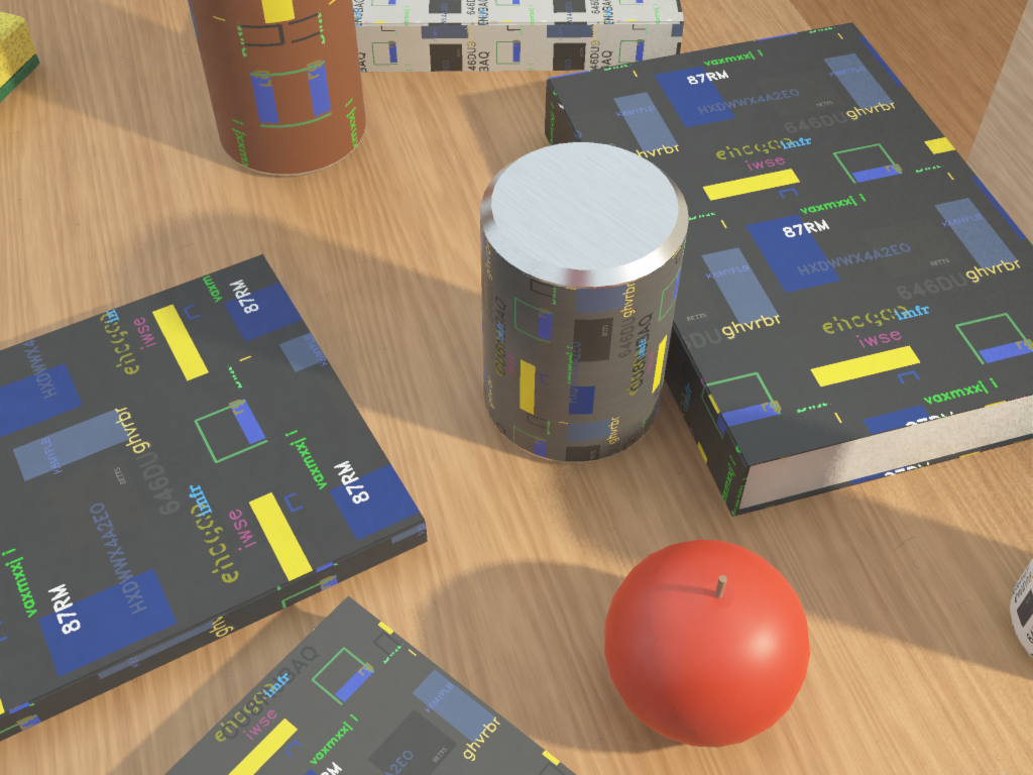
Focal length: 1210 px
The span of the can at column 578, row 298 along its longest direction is 12.6 cm.
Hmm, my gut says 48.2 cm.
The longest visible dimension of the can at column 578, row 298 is 12.6 cm.
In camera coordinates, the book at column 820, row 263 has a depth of 51.6 cm.
